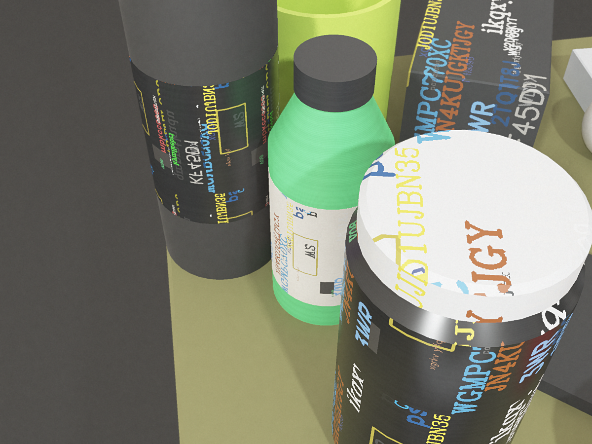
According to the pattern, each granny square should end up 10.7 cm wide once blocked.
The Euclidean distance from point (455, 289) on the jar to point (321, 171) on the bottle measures 10 cm.
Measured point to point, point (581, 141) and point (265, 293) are 21.5 cm apart.
